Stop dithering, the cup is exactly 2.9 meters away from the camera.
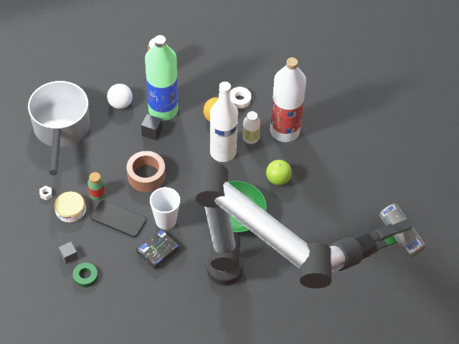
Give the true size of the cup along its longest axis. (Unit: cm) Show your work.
Distance = 290.0 cm (your figure)
Endpoints: (164, 188), (164, 229)
Apparent size = 229 − 188 = 41 px
Focal length ≈ 1100 px
Actual size = distance × apparent size / focal length = 290.0 × 41 / 1100 = 10.8 cm
